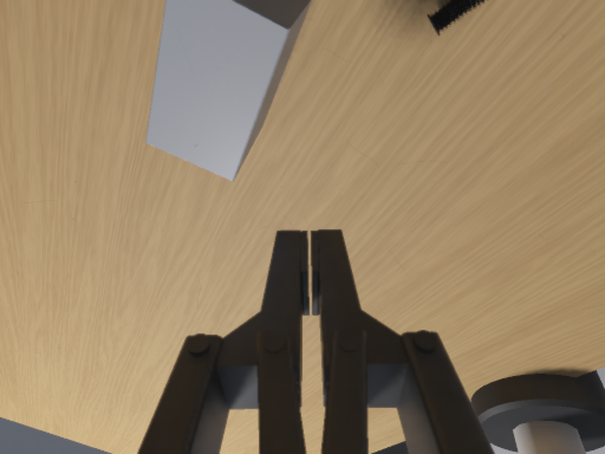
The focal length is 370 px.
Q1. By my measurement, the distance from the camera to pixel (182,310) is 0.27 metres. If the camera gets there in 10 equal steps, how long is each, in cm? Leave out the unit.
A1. 2.7

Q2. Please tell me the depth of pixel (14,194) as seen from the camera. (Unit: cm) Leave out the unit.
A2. 21.6

